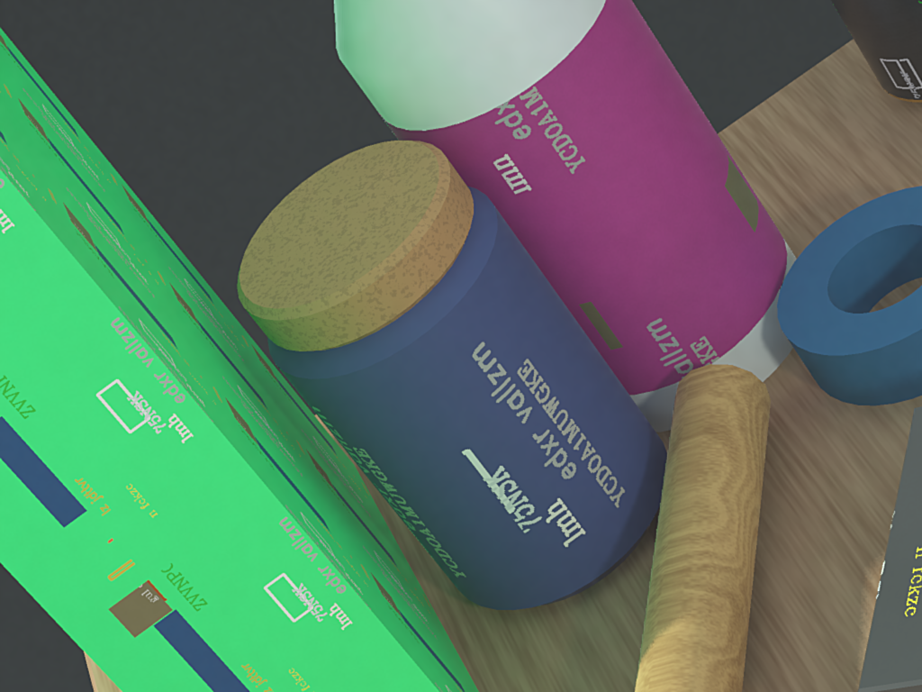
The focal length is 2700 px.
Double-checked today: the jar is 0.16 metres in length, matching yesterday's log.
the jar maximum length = 0.16 metres
